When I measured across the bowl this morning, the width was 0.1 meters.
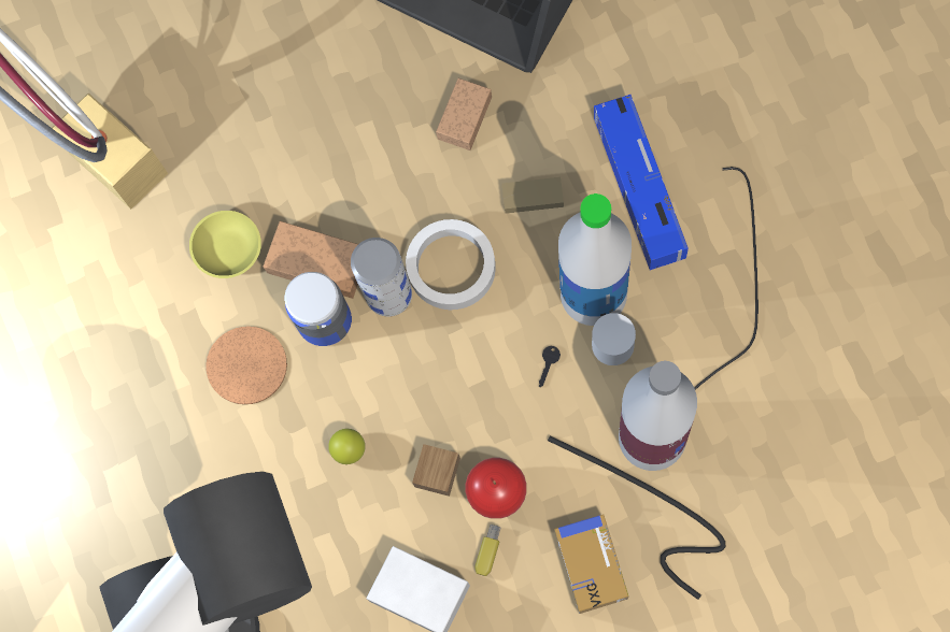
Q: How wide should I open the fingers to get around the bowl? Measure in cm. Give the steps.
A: Real span = 10.0 cm, as given
There's nothing to calculate: the width is 10.0 cm.
